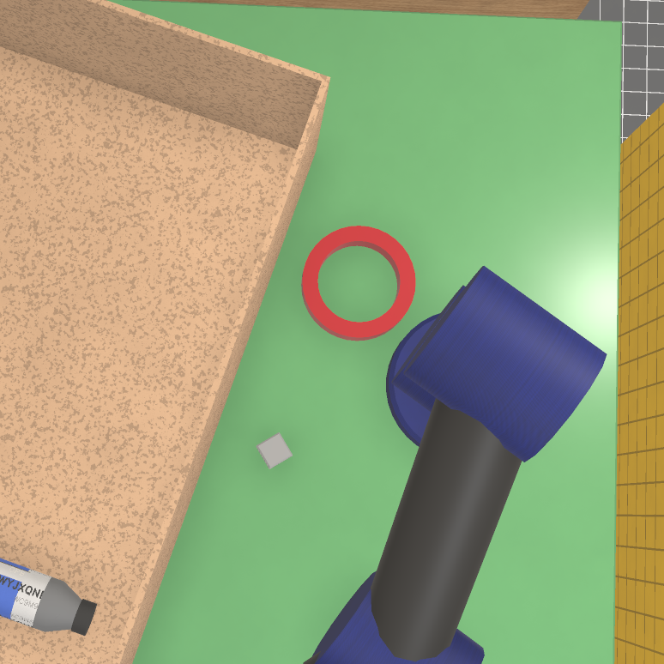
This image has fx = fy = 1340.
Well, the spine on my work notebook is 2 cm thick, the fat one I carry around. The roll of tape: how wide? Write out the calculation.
Depth ≈ 124.0 cm
Edge pixels: (317, 323), (398, 242)
Size in pixels = √((398 - 317)² + (323 - 242)²) = 115 px
Actual size = depth · size in pixels / focal length = 124.0 · 115 / 1340 = 10.6 cm
